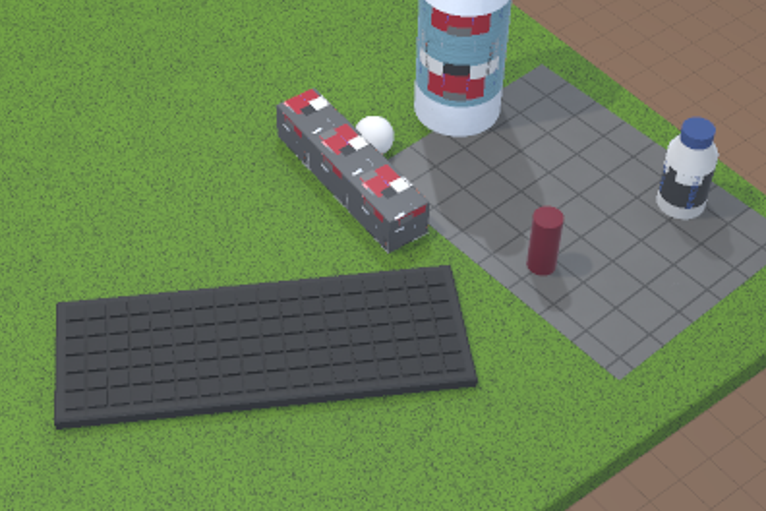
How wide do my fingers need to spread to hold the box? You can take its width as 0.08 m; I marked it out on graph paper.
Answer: 0.08 m
